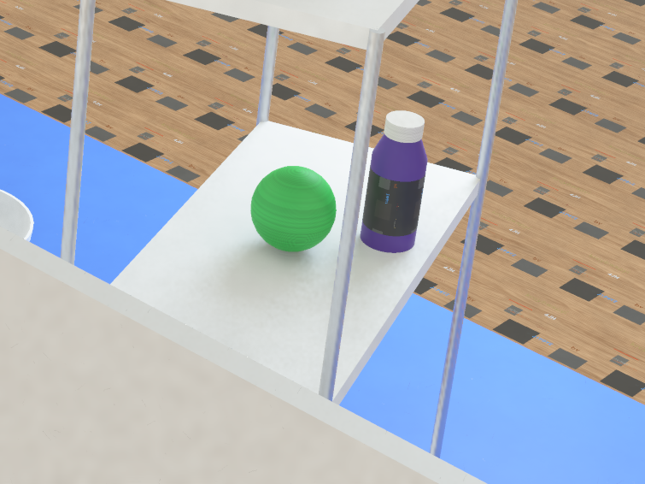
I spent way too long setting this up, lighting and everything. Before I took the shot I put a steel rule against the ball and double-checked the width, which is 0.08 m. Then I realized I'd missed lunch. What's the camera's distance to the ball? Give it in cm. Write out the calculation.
Real size ≈ 8.0 cm (your figure)
Edge pixels: (263, 178), (323, 238)
Apparent size = sqrt((323 - 263)^2 + (238 - 178)^2) = 85 px
Focal length ≈ 2250 px
Distance from the camera = focal length * real size / apparent size = 2250 * 8.0 / 85 = 211.8 cm
